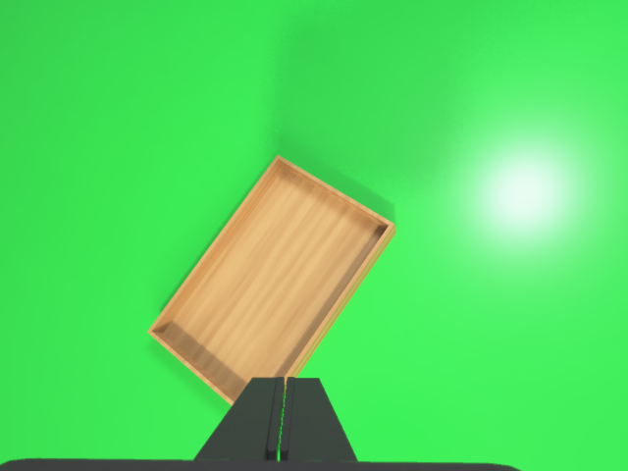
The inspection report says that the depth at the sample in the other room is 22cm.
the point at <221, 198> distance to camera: 30.8cm
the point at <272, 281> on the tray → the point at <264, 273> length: 0.7cm
